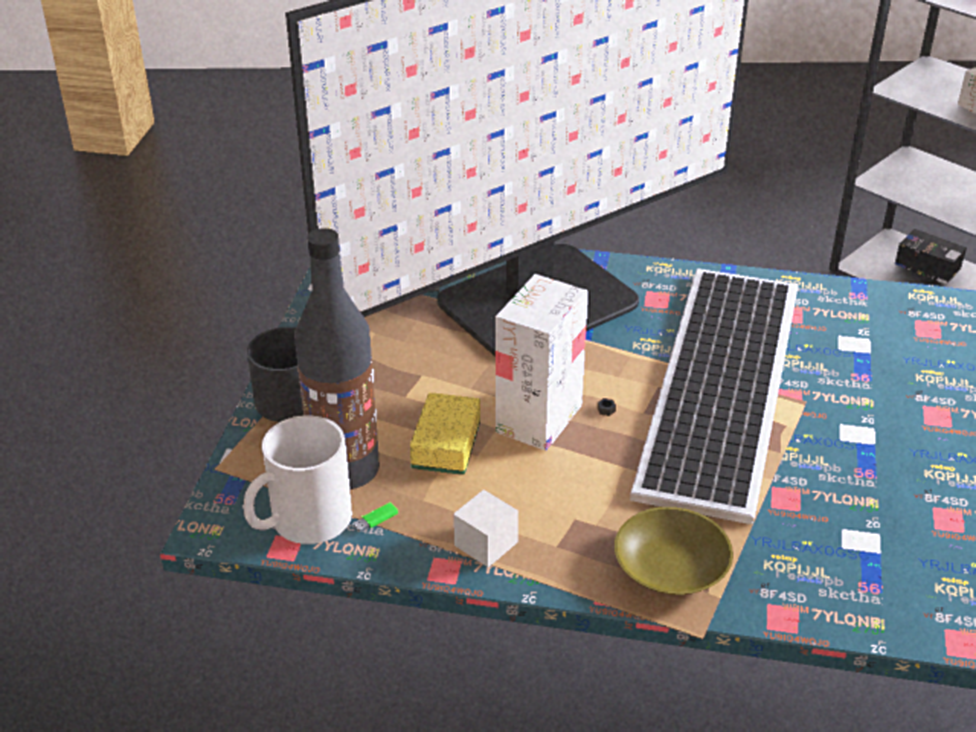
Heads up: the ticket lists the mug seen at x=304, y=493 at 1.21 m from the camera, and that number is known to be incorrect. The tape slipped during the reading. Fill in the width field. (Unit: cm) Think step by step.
Distance from the camera ≈ 133.6 cm
Edge pixels: (255, 480), (346, 480)
Size in the image = 346 − 255 = 91 px
Focal length ≈ 1330 px
Physical size = distance from the camera × size in the image ÷ focal length = 133.6 × 91 ÷ 1330 = 9.1 cm
